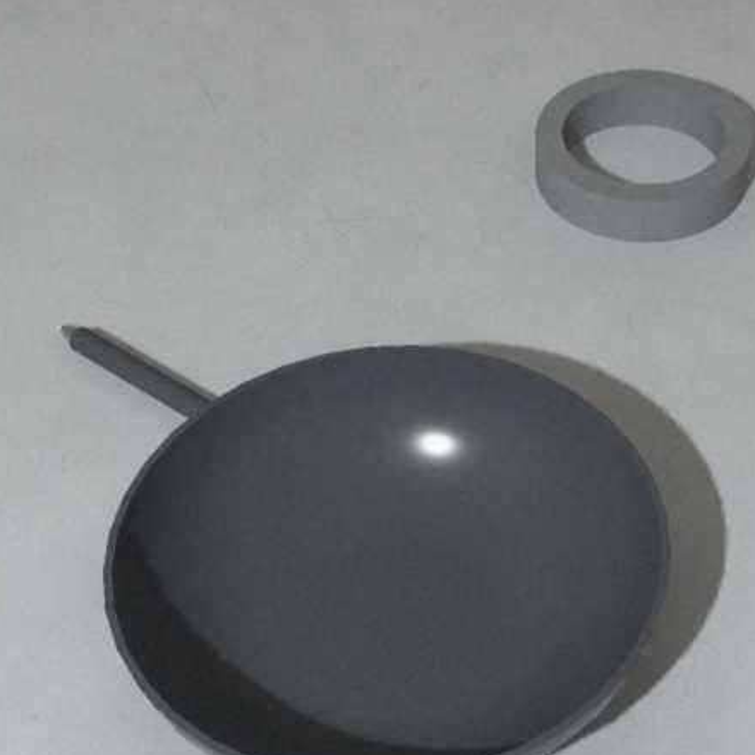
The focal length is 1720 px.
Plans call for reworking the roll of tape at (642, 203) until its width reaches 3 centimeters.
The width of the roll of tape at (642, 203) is 9.8 centimeters.
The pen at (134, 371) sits 70.7 centimeters from the camera.
